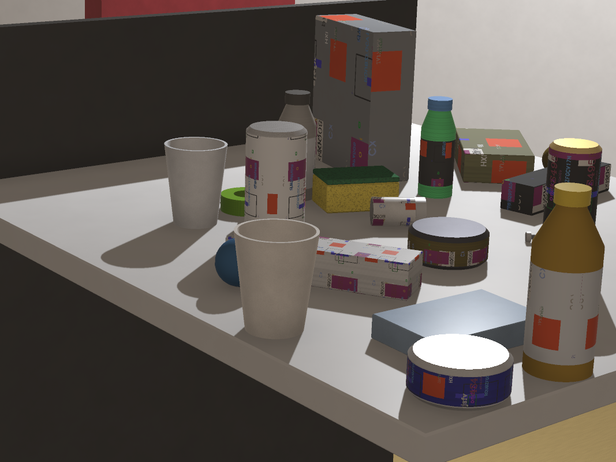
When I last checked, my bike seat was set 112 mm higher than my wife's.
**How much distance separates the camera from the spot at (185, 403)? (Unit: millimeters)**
2001 mm

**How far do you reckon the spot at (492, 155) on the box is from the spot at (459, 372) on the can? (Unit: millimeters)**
737 mm

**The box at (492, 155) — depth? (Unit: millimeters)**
1773 mm

